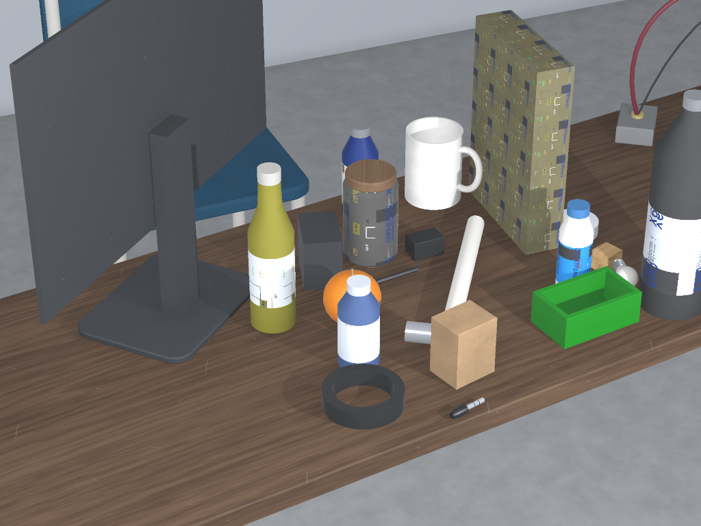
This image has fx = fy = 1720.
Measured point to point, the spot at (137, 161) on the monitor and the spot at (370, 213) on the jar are 0.36 metres apart.
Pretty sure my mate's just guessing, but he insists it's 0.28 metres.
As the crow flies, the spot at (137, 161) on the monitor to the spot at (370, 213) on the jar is 0.36 metres.
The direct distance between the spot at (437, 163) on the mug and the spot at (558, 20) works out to 2.85 metres.
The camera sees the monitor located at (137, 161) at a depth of 2.12 metres.
